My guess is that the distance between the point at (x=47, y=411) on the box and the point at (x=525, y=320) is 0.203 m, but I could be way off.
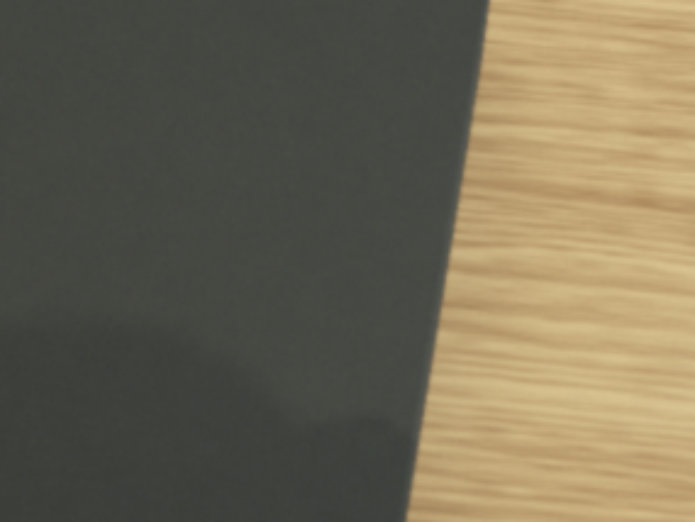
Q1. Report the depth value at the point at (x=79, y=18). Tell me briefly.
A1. It's roughly 0.215 m from the lens.

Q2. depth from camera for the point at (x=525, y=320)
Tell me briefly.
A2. Roughly 0.211 m from the viewpoint.

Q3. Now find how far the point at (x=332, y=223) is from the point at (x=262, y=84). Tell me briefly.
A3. I get 0.032 m.

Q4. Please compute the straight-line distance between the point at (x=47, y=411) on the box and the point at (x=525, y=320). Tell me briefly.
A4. Close to 0.088 m.

